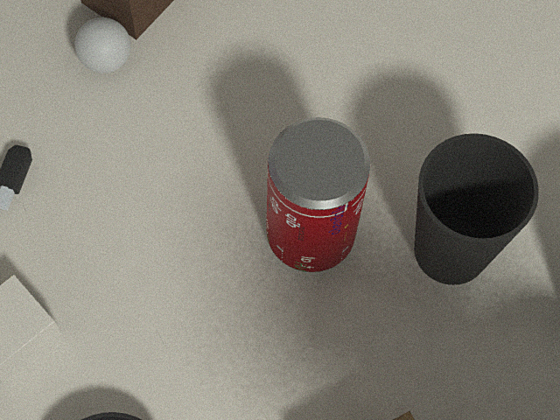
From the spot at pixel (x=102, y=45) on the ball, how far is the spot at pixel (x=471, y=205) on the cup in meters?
0.3 metres.

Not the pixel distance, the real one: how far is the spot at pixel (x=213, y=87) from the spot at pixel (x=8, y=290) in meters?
0.228 metres.

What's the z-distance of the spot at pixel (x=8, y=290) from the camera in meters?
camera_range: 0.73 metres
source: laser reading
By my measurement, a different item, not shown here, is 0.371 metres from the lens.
0.73 metres.

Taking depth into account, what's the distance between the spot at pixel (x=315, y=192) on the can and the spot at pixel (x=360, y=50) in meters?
0.211 metres.

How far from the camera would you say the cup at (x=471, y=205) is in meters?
0.765 metres.

